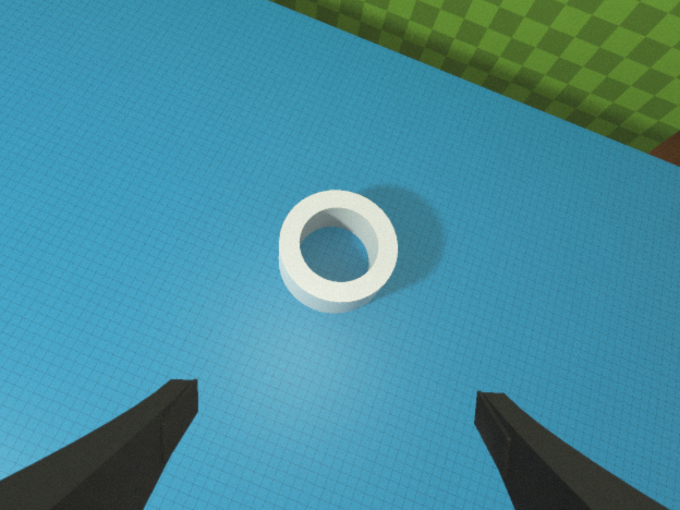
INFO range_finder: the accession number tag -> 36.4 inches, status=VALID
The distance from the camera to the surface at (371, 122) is 21.6 inches.
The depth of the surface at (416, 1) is 29.9 inches.
